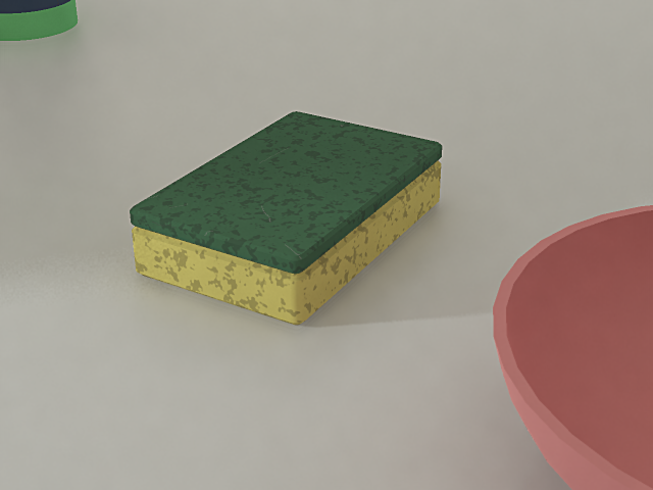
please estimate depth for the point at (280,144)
0.376 meters.

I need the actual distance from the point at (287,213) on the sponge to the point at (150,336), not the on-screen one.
0.057 meters.

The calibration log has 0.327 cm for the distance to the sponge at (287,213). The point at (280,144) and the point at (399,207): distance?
0.052 meters.

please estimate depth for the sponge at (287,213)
About 0.327 meters, going by the photo. Is 0.327 cm a typo?

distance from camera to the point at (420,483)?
0.254 meters.

